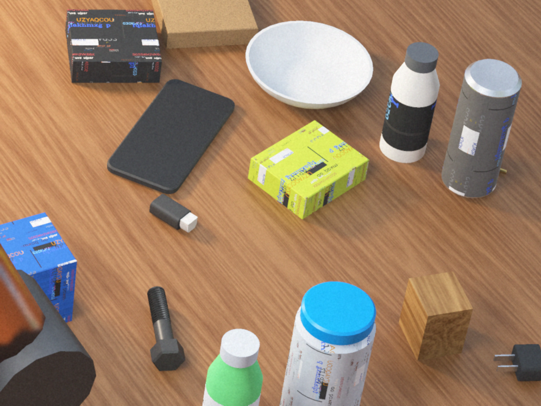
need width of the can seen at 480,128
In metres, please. 0.05 m or so.
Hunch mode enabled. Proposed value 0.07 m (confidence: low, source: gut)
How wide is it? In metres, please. Somewhere near 0.05 m.
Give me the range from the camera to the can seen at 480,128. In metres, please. It's 2.05 m away.
